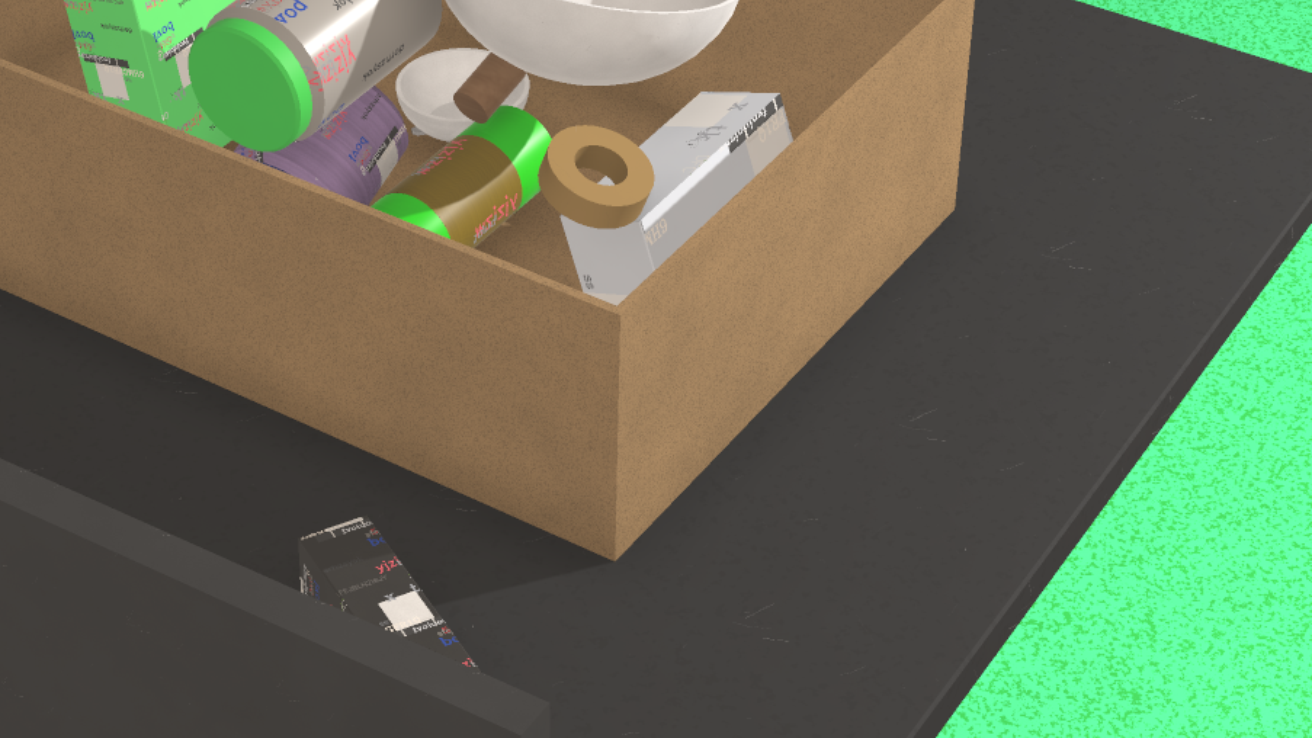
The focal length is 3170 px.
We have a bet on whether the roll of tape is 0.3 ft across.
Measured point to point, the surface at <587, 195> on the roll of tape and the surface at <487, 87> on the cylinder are 0.7 ft apart.
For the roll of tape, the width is 0.2 ft.
